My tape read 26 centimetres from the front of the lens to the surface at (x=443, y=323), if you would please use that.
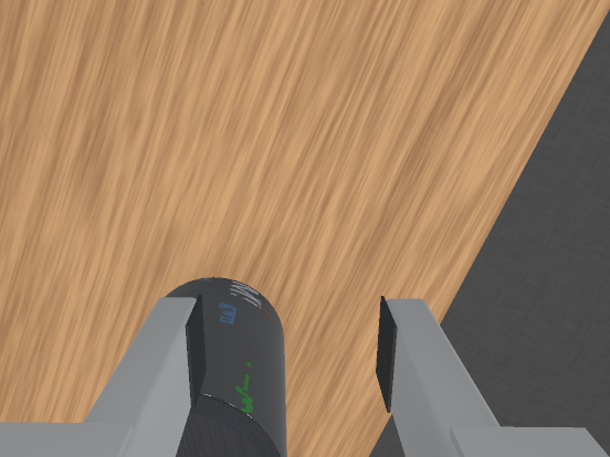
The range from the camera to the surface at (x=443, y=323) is 26 centimetres.
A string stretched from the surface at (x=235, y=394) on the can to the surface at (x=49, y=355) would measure 16 centimetres.
